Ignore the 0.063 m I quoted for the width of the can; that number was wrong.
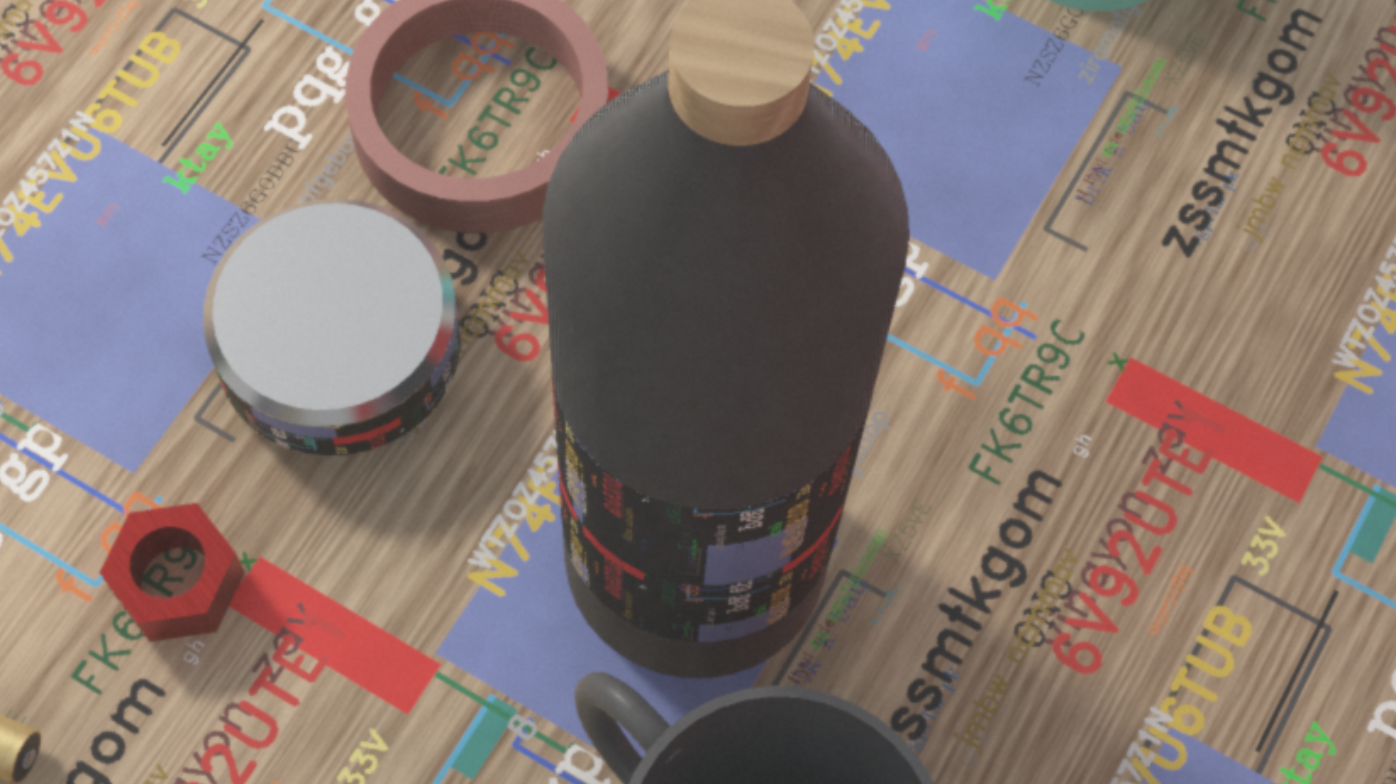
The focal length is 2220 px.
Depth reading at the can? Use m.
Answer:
0.74 m.
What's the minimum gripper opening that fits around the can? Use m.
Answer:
0.083 m.
